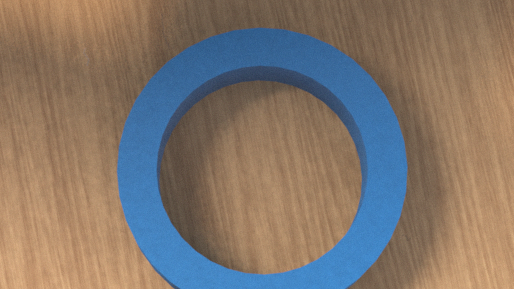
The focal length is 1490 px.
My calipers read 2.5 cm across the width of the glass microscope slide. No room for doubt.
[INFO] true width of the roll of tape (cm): 10
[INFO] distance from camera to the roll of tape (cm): 54
